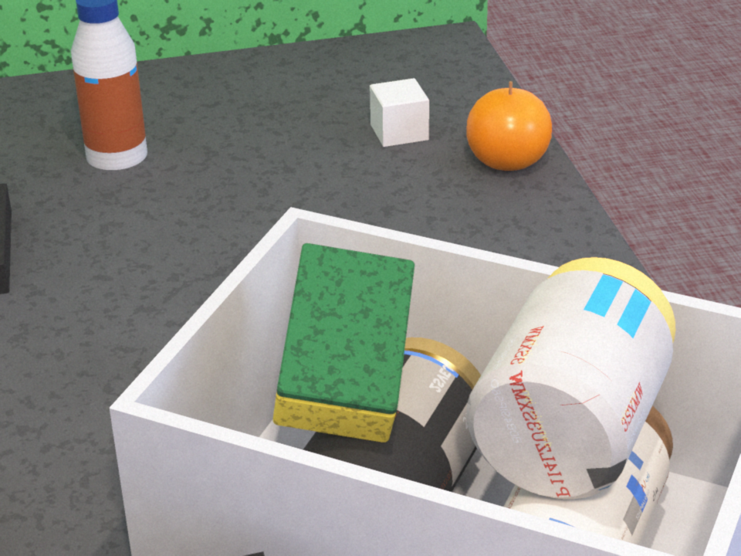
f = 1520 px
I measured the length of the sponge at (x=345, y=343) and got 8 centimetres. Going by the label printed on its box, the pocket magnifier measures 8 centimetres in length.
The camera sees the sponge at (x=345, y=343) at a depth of 63 centimetres.
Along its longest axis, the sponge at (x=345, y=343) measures 8 centimetres.
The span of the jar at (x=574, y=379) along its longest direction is 10 centimetres.
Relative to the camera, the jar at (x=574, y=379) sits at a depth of 58 centimetres.
